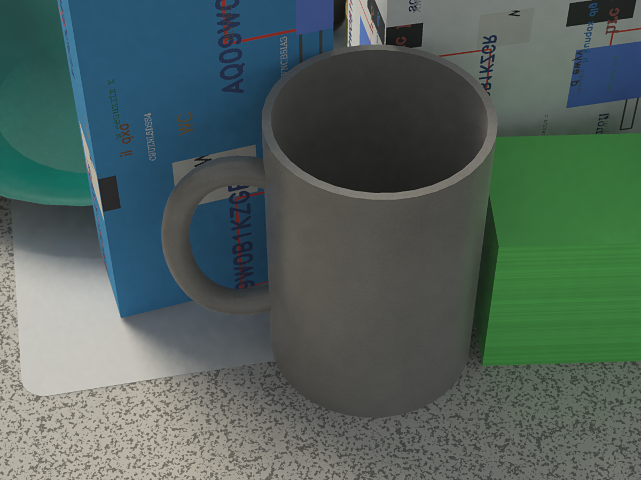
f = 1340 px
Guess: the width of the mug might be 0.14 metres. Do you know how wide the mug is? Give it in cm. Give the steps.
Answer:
Depth ≈ 45.5 cm
Endpoints: (166, 204), (482, 244)
Apparent span = √((482 - 166)² + (244 - 204)²) = 319 px
True span = depth × apparent span / focal length = 45.5 × 319 / 1340 = 10.8 cm
